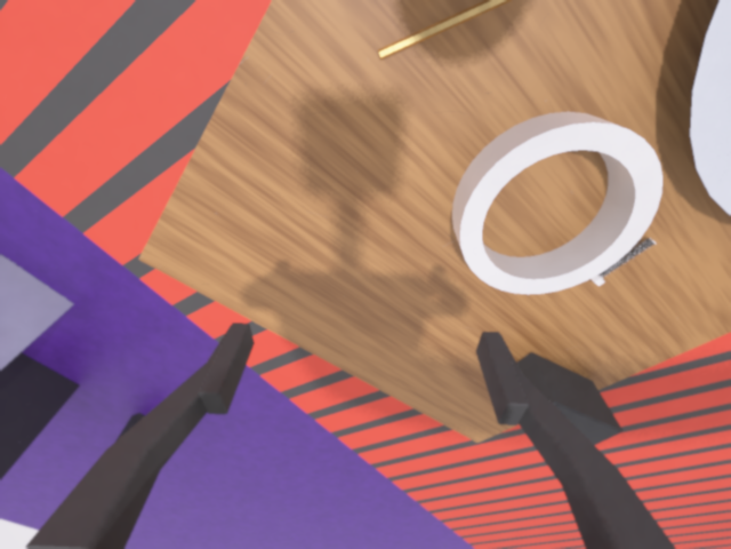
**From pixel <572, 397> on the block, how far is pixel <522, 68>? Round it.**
23 centimetres.

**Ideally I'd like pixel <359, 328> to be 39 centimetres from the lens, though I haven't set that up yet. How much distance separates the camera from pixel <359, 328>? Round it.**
26 centimetres.

